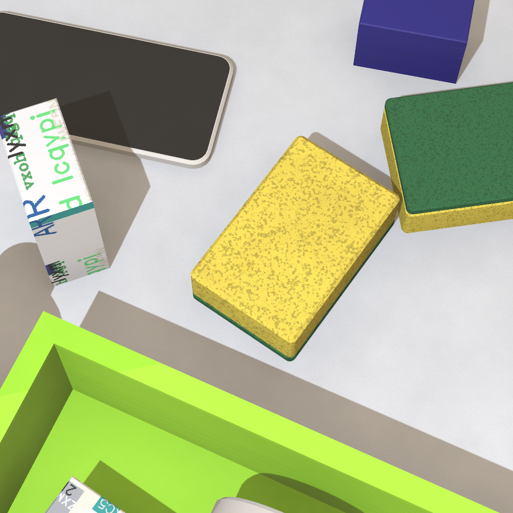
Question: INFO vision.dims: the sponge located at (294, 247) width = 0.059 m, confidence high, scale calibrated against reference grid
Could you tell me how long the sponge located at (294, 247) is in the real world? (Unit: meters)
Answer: 0.089 m

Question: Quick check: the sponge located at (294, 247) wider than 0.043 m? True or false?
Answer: True

